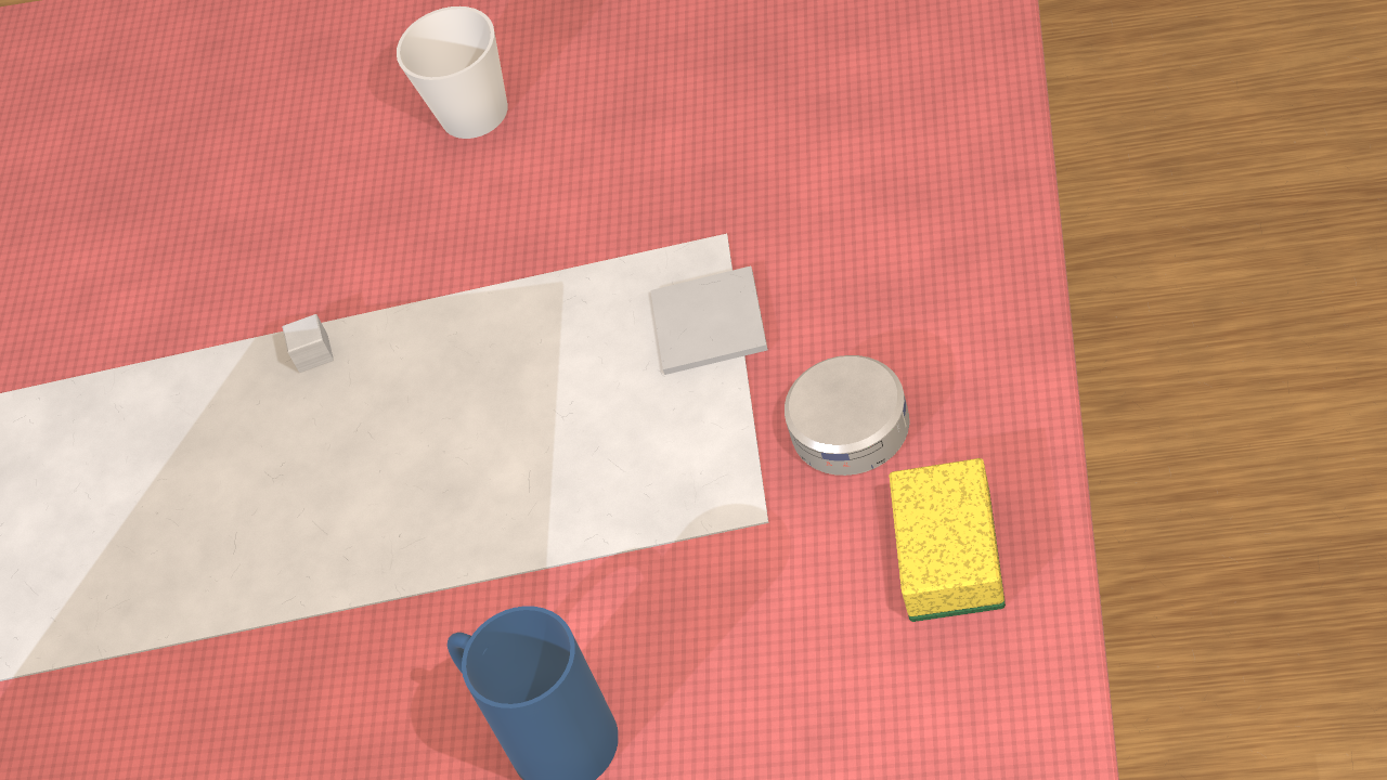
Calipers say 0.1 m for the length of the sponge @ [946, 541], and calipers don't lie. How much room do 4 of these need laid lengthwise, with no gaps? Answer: 0.4 m
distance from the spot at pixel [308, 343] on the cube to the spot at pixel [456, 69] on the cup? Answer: 0.28 m
